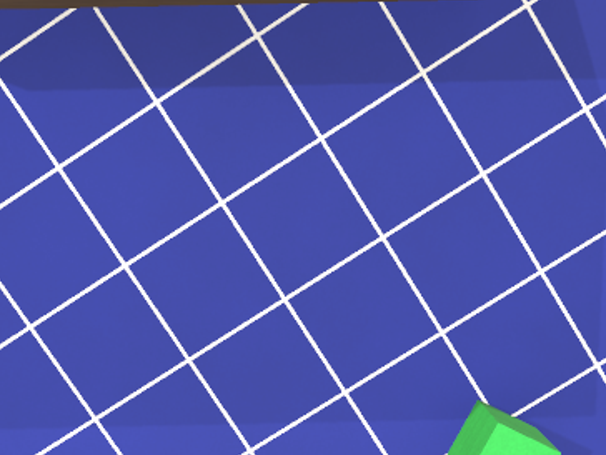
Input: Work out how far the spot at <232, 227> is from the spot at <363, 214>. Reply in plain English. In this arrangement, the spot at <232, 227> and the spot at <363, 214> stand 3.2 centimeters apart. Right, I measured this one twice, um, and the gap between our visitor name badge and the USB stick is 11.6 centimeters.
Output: Straight-line distance, the spot at <232, 227> to the spot at <363, 214>: 3.2 centimeters.
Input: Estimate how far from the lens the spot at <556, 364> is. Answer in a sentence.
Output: The spot at <556, 364> has a depth from the camera of 20.8 centimeters.
